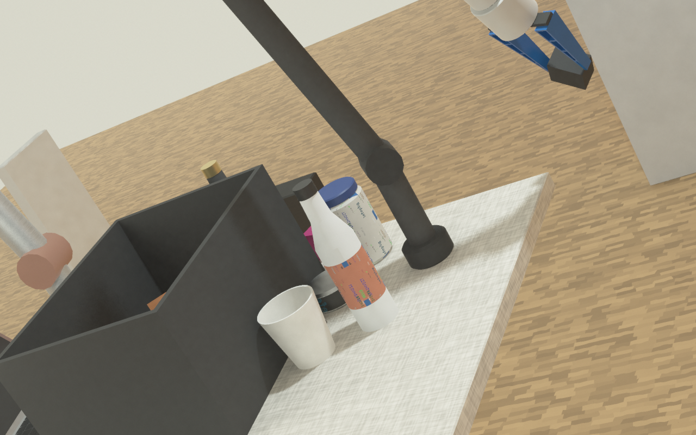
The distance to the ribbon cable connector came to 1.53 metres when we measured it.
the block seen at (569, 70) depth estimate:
1.68 metres.
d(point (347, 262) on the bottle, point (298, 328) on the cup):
0.11 metres.
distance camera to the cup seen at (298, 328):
1.61 metres.
